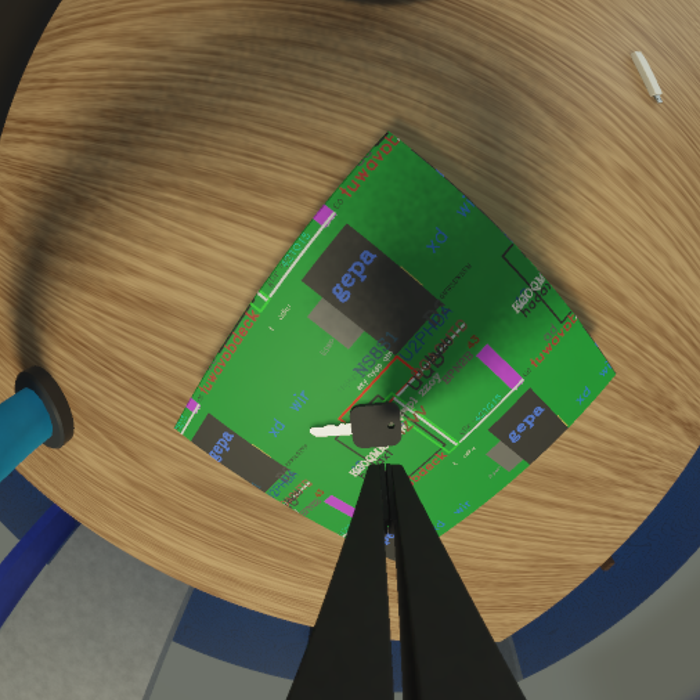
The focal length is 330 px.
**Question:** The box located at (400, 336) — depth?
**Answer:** 6.1 inches

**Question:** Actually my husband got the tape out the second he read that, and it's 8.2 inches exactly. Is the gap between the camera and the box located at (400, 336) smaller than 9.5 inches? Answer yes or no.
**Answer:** yes

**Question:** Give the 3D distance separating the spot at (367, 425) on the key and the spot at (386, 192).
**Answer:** 6 inches

